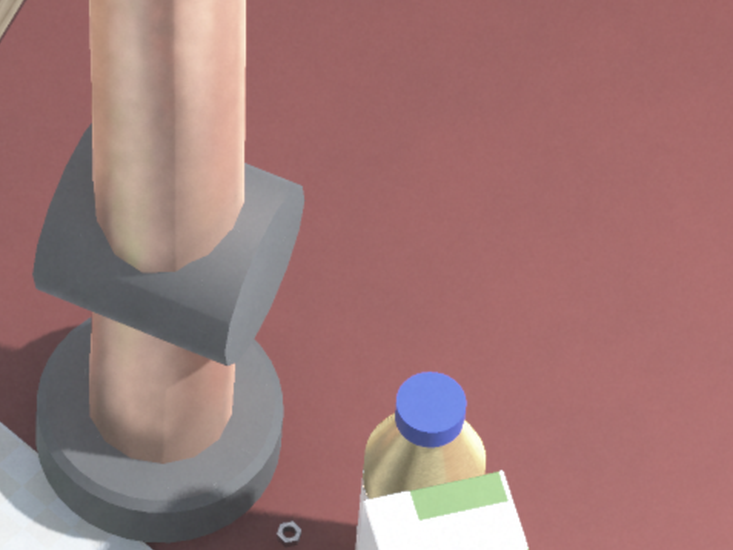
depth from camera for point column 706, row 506 3.8 m
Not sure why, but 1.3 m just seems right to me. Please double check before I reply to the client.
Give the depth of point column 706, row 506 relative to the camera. 3.8 m
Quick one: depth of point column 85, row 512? 3.7 m
